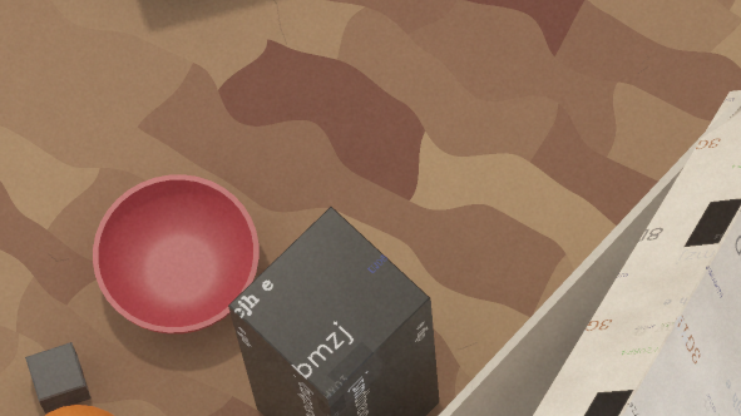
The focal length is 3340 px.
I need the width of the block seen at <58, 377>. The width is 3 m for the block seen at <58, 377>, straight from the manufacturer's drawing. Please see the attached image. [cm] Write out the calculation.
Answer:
3 m can't be right, so I'll go by the picture.
Depth: about 182.6 cm
Opposite edges: (33, 385), (81, 370)
Size in the image = sqrt((81 - 33)^2 + (385 - 370)^2) = 50 px
Actual size = depth * size in the image / focal length = 182.6 * 50 / 3340 = 2.7 cm
